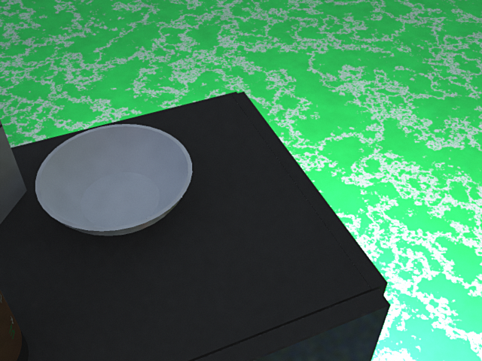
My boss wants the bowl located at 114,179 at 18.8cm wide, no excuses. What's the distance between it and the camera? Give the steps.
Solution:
Physical size ≈ 10.9 cm
Edge pixels: (35, 180), (190, 180)
Apparent size = 190 − 35 = 155 px
Focal length ≈ 560 px
Depth = focal length × physical size / apparent size = 560 × 10.9 / 155 = 39.4 cm
